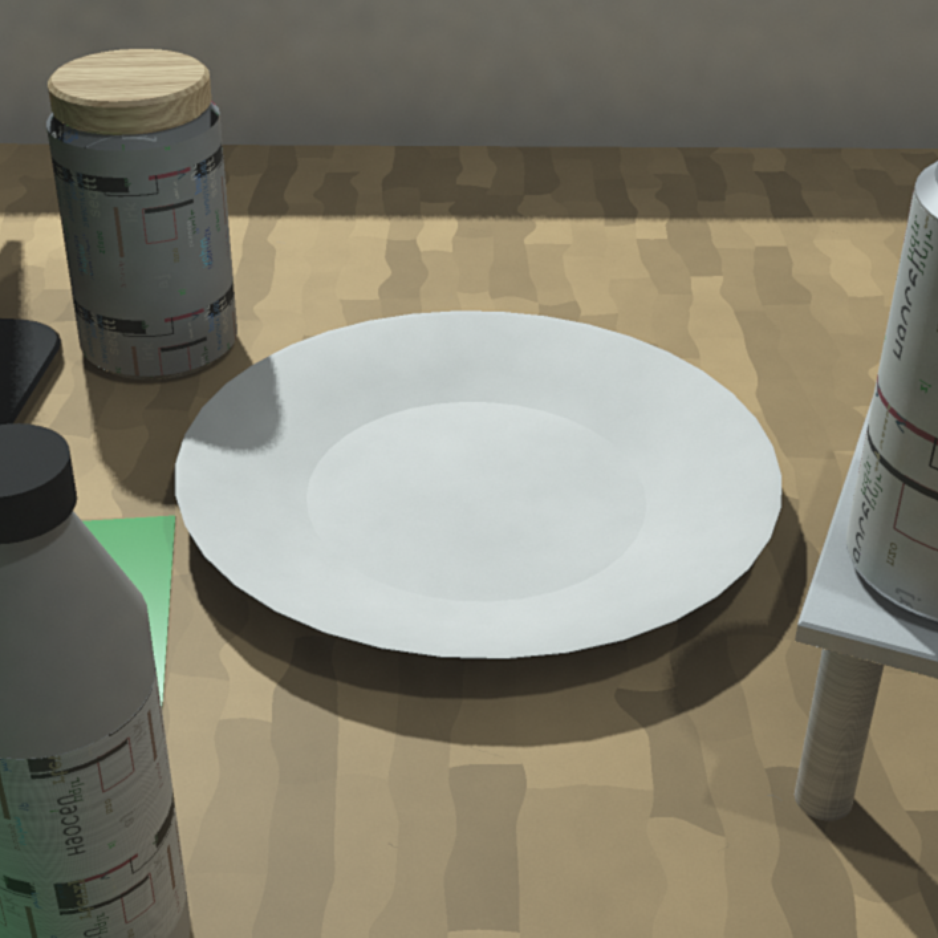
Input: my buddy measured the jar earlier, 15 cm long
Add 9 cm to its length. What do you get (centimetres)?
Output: 24 cm
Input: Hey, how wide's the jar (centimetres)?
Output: 7.4 cm
